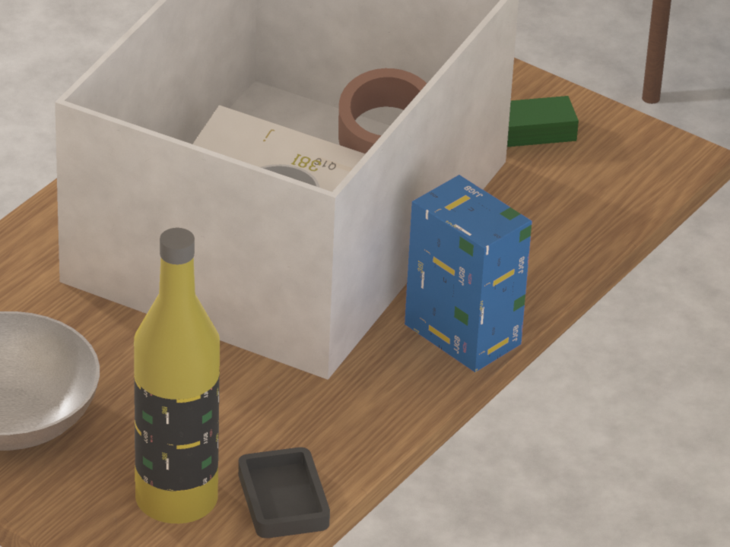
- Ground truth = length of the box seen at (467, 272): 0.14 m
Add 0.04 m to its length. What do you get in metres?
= 0.18
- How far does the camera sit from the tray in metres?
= 2.44
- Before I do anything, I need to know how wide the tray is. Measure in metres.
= 0.06
